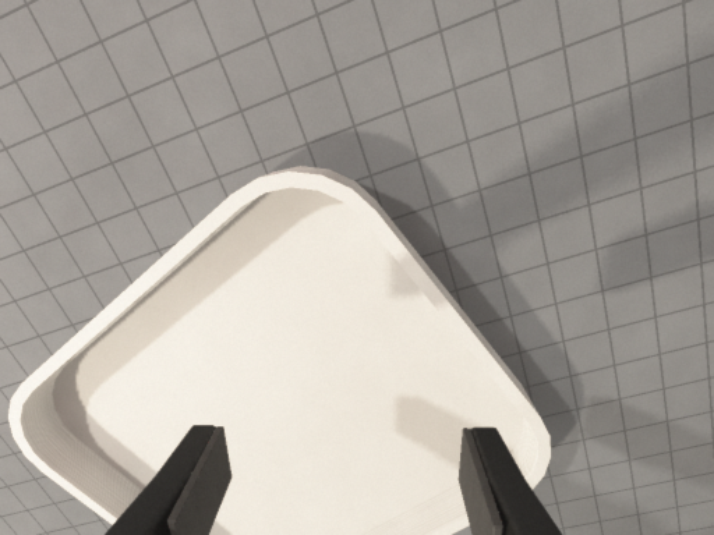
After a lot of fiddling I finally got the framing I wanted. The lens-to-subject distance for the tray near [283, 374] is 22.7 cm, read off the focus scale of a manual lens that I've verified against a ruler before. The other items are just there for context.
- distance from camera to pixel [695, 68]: 16.8 cm
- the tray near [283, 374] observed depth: 22.7 cm
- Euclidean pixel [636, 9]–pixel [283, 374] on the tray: 24.4 cm
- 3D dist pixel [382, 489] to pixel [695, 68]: 28.1 cm
